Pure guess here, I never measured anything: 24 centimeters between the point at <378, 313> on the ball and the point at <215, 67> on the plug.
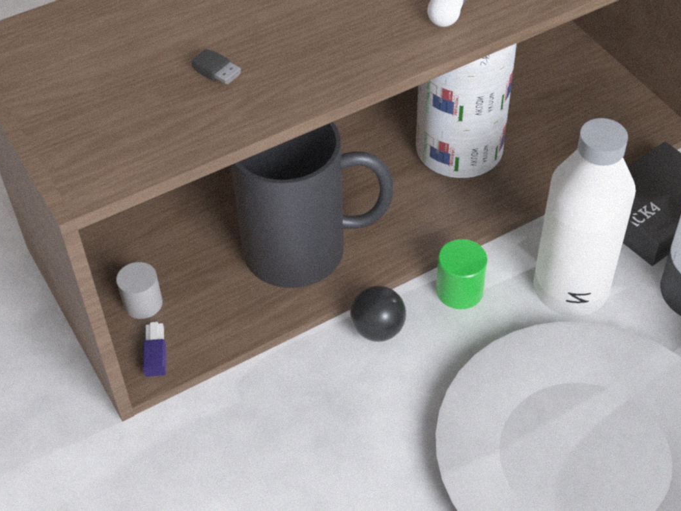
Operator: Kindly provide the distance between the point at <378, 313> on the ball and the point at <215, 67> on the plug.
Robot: 21 centimeters
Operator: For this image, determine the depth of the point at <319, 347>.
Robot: 82.2 centimeters
